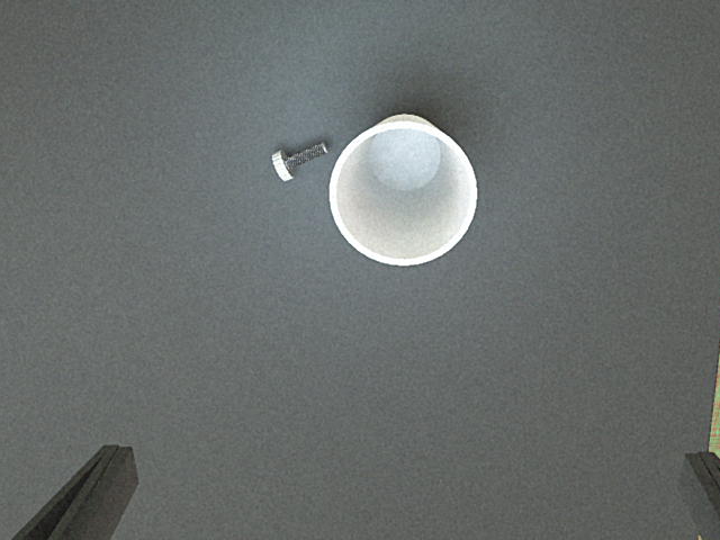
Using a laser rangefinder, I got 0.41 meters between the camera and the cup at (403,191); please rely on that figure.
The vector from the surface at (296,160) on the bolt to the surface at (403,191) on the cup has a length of 0.064 meters.
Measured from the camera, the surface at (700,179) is 0.4 meters away.
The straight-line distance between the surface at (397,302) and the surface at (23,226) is 0.233 meters.
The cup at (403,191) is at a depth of 0.41 meters.
